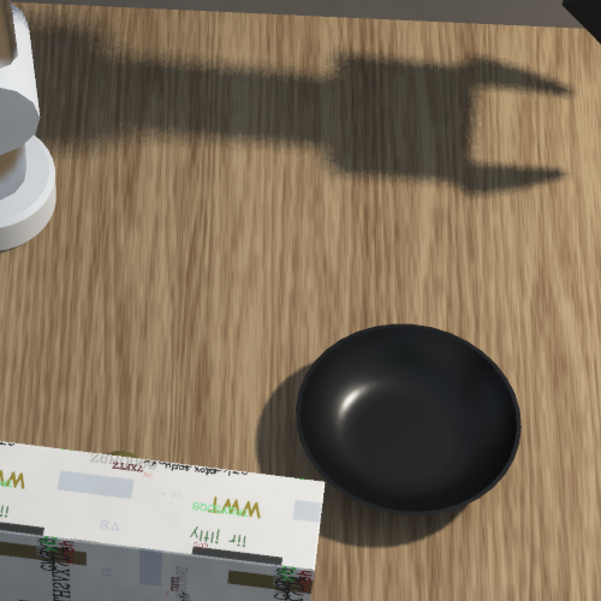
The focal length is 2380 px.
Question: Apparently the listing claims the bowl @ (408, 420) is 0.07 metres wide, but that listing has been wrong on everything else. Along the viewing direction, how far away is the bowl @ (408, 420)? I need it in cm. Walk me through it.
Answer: Physical size ≈ 15.1 cm
Edge pixels: (302, 384), (514, 455)
Apparent size = sqrt((514 - 302)^2 + (455 - 384)^2) = 224 px
Distance = focal length * physical size / apparent size = 2380 * 15.1 / 224 = 160.4 cm
